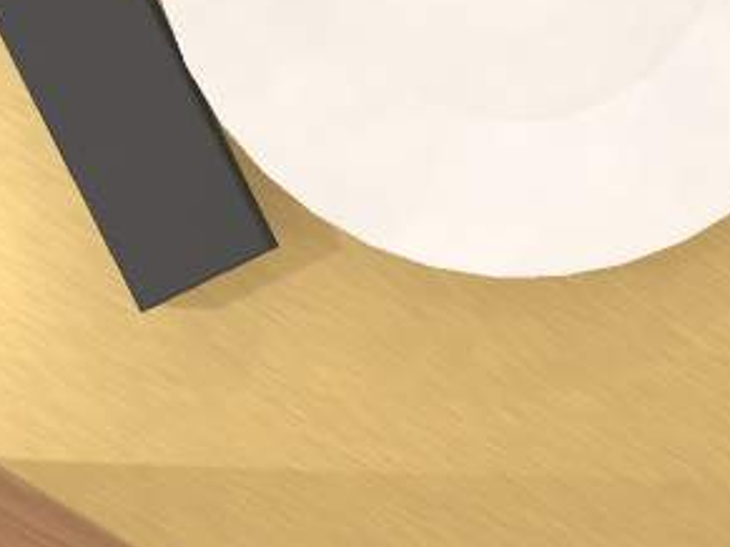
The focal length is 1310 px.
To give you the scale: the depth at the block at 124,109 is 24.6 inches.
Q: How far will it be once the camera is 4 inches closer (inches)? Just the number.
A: 20.6
